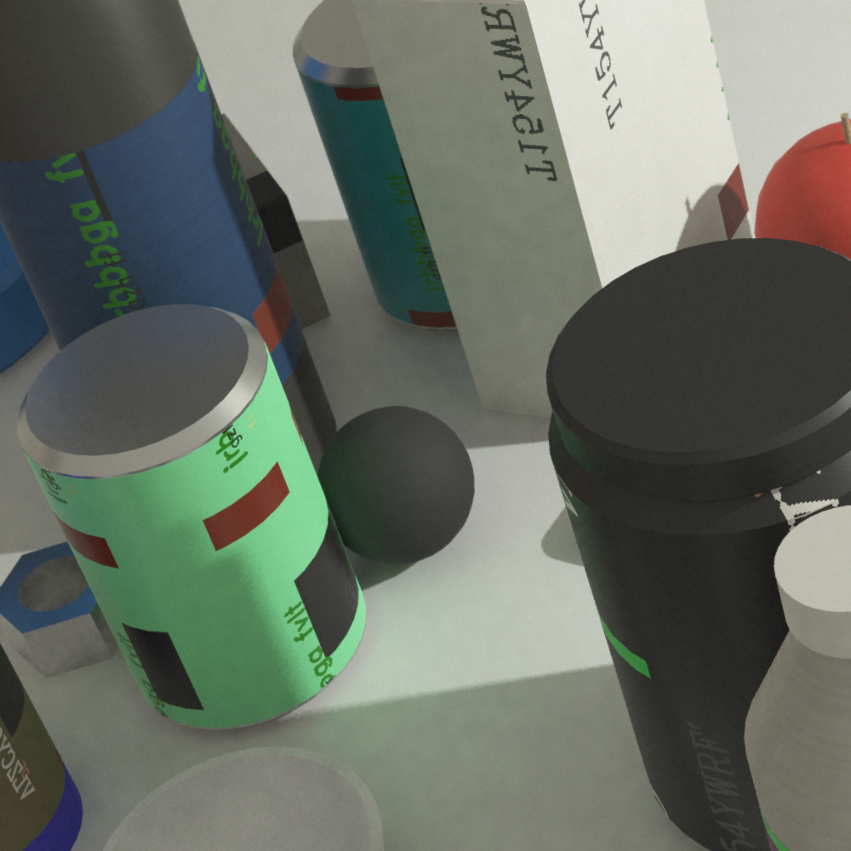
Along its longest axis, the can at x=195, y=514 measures 12.6 centimetres.
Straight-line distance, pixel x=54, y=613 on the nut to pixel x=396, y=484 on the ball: 11.8 centimetres.
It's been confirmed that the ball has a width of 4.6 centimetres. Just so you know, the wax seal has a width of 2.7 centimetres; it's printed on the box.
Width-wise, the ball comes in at 4.6 centimetres.
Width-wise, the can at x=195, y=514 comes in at 7.3 centimetres.
